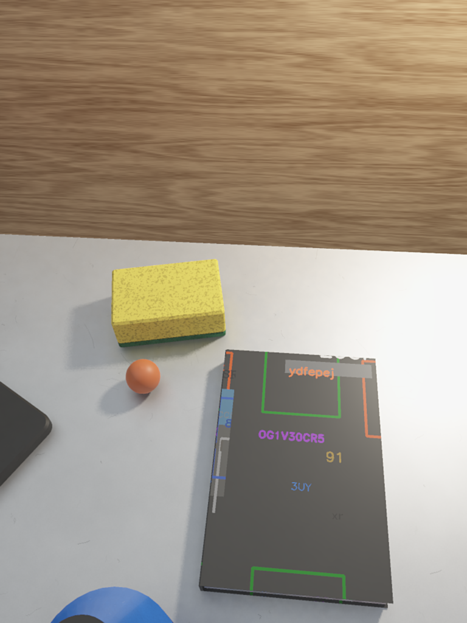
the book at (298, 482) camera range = 0.393 metres.
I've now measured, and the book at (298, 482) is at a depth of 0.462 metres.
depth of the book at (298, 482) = 0.462 metres.
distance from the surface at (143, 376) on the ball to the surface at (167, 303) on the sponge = 0.078 metres.
